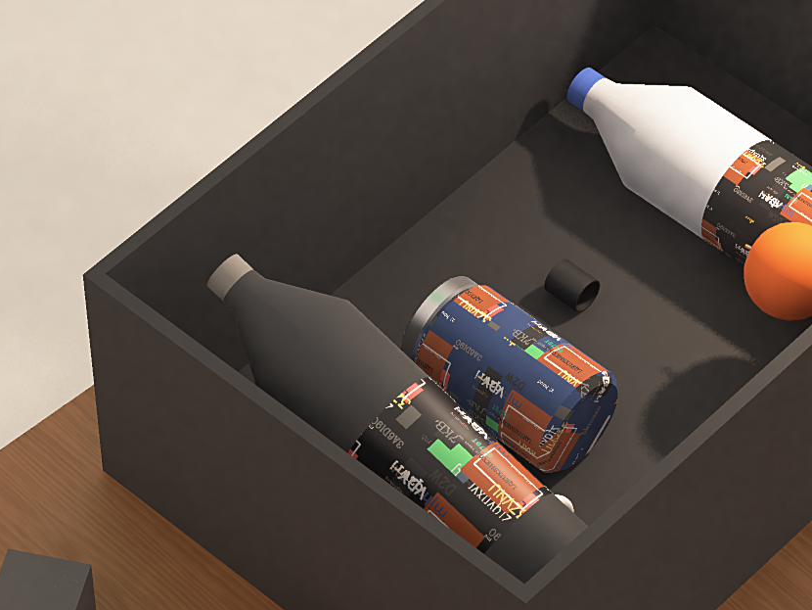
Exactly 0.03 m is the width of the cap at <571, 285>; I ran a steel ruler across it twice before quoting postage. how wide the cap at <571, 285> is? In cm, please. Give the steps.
True size = 3.0 cm (as stated)
Answer: 3.0 cm
